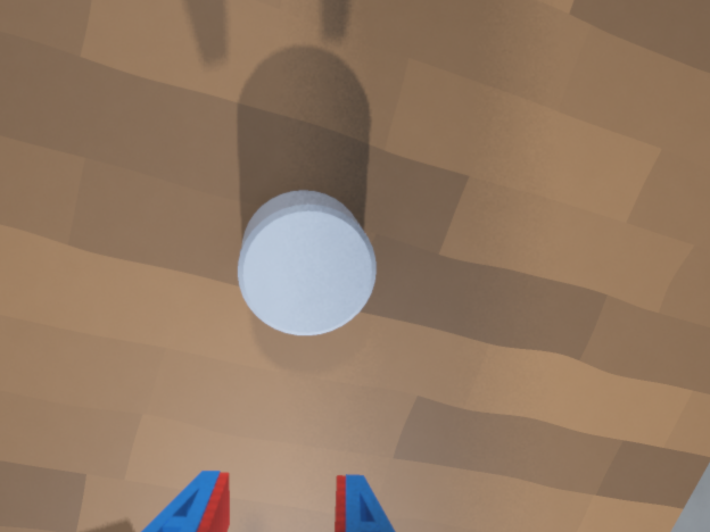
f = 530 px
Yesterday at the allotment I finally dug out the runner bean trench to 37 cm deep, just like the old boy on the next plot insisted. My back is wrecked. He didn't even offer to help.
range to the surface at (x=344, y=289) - 12.9 cm
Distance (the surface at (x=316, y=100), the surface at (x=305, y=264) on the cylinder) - 4.3 cm
